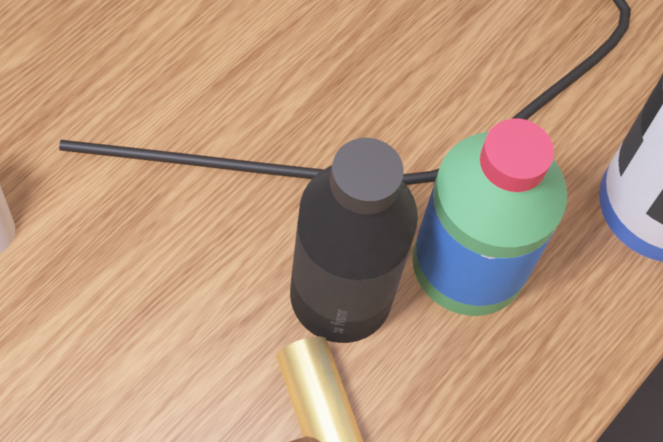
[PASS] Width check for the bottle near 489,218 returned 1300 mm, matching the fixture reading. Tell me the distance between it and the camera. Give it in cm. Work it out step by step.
1300 mm can't be right, so I'll go by the picture.
Actual span ≈ 5.8 cm
Edge pixels: (434, 185), (545, 246)
Span in pixels = √((545 - 434)² + (246 - 185)²) = 127 px
Focal length ≈ 1210 px
Depth = focal length · actual span / span in pixels = 1210 · 5.8 / 127 = 55.3 cm
